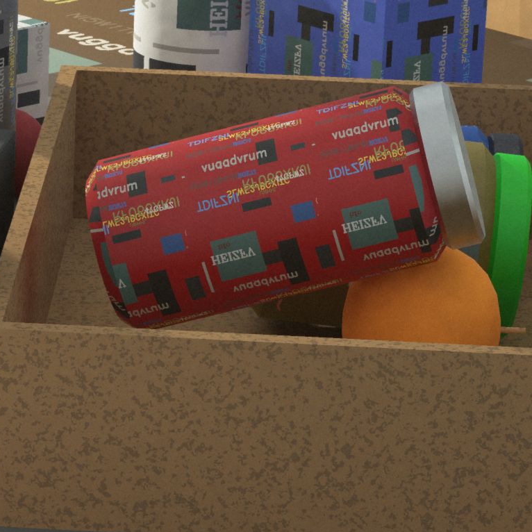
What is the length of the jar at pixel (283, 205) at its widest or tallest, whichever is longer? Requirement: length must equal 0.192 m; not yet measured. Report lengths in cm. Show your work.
Depth ≈ 117.1 cm
Edge pixels: (95, 253), (469, 160)
Span in pixels = √((469 − 95)² + (253 − 160)²) = 385 px
Focal length ≈ 3110 px
True span = depth × span in pixels / focal length = 117.1 × 385 / 3110 = 14.5 cm
